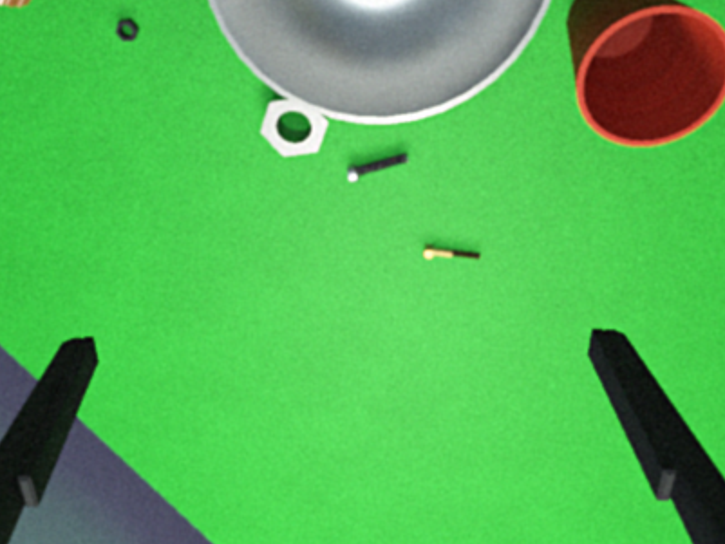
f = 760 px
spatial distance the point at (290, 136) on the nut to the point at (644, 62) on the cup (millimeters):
220
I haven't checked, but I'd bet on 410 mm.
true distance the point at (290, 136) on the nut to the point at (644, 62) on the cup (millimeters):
220
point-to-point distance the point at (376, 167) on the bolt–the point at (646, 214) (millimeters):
189
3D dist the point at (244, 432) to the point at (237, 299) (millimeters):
154
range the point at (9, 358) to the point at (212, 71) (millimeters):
403
